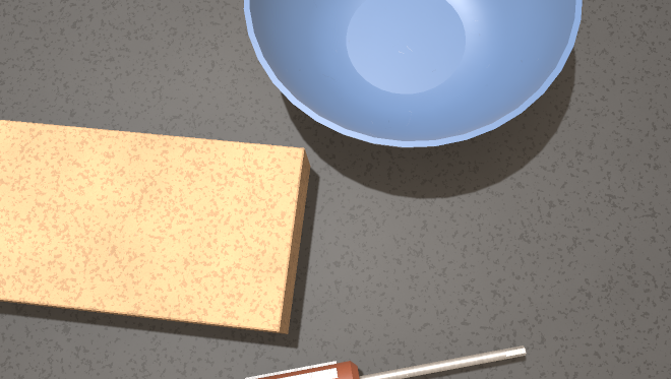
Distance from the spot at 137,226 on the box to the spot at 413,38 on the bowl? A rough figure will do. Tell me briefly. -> ~19 centimeters
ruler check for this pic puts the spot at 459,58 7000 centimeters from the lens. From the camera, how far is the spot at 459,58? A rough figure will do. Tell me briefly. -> 7000 centimeters can't be right. It looks like about 35 centimeters.
